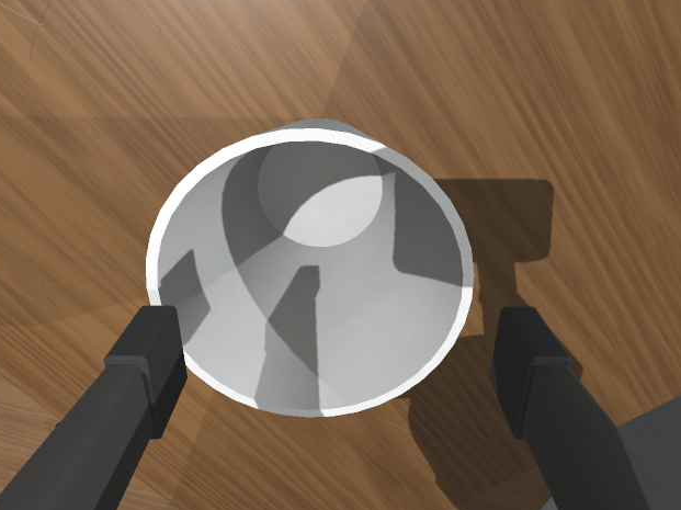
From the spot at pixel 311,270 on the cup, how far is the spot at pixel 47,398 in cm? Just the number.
18.1
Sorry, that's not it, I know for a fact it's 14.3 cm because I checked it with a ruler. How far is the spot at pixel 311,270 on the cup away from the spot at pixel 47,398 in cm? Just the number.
14.3
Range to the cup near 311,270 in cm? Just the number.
17
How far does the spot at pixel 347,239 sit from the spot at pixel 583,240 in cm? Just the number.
9.3
